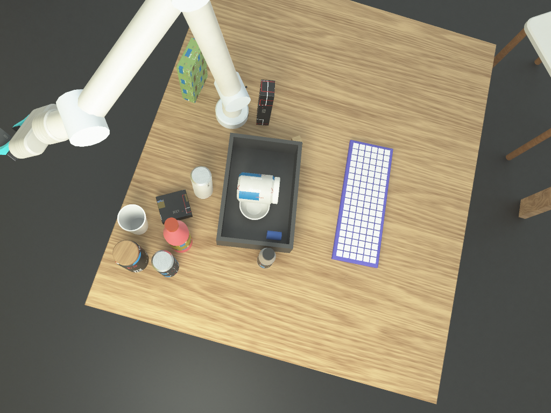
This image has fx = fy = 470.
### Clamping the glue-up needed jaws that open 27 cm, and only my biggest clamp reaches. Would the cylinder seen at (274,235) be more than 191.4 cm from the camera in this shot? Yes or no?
No

